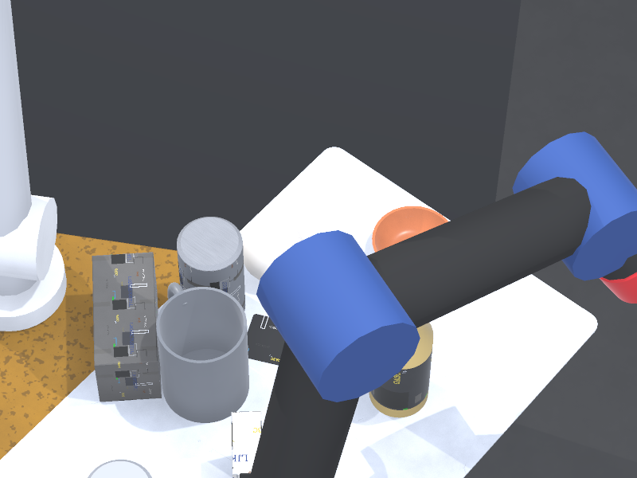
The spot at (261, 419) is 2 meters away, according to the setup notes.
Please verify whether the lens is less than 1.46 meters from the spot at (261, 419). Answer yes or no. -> No
